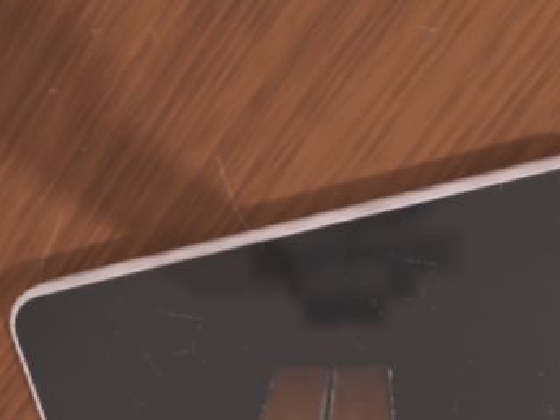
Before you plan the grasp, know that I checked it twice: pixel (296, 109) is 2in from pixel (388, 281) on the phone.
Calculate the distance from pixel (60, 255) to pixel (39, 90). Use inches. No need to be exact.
2in
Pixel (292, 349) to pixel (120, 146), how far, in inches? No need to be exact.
3in
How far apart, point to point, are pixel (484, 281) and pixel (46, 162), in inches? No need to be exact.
5in
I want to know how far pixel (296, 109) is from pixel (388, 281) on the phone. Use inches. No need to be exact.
2in
